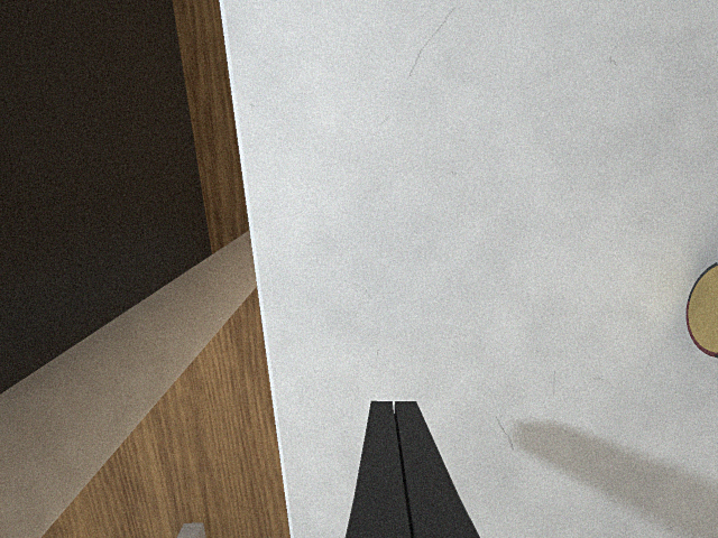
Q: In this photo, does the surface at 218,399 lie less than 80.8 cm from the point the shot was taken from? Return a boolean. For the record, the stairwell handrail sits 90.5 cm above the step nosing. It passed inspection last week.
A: false
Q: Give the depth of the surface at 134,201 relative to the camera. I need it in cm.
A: 70
